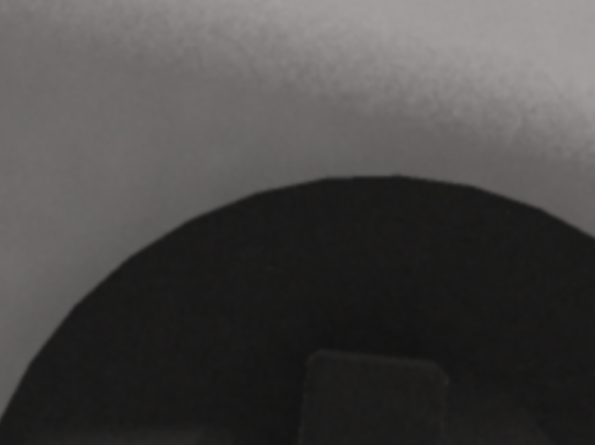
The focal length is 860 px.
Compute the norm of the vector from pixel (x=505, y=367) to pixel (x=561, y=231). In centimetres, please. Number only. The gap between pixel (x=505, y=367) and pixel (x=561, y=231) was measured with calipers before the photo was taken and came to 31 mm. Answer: 3.1
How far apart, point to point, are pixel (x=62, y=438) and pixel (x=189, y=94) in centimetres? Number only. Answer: 7.6
